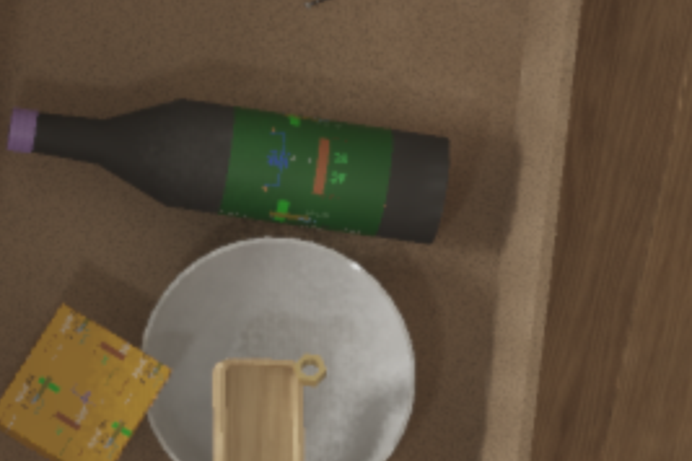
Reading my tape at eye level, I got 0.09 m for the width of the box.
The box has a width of 0.09 m.
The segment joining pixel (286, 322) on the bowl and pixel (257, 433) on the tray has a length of 0.12 m.
